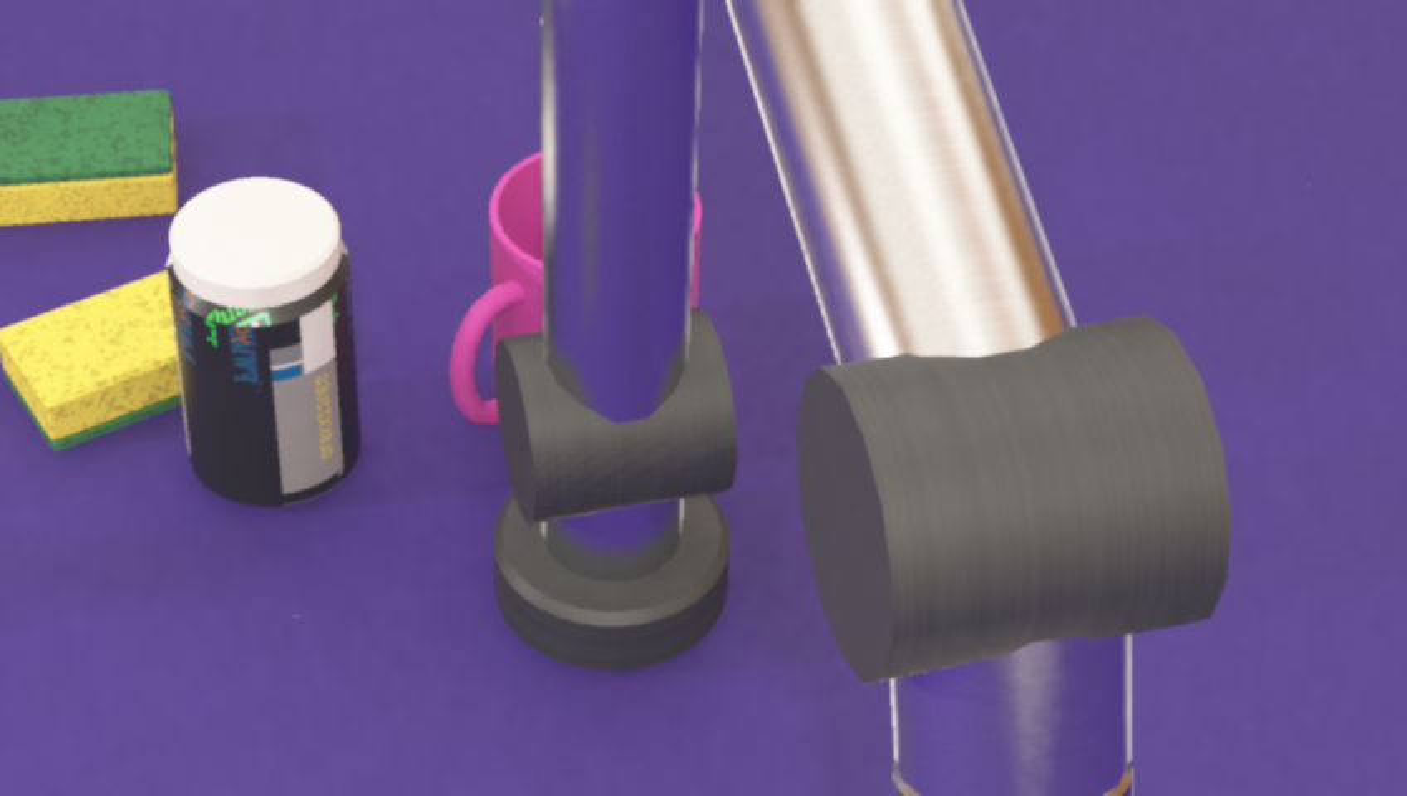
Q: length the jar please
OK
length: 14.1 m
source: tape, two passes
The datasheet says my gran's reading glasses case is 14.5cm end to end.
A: About 14.1cm, going by the photo. Is 14.1 m a typo?
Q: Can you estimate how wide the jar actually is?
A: approx. 7.2cm
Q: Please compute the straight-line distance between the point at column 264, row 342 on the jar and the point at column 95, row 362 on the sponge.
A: approx. 12.7cm
